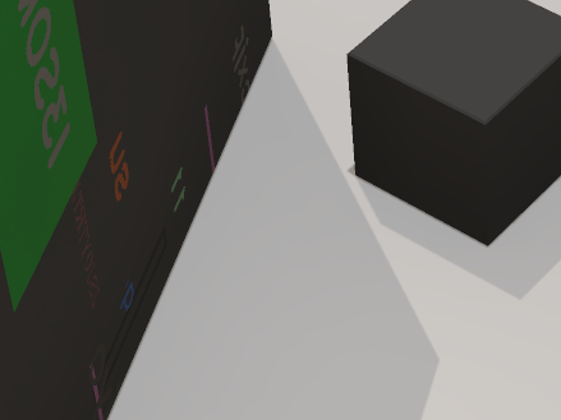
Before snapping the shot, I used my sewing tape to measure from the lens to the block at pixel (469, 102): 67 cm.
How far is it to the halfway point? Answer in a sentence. That would be 33.5 cm.
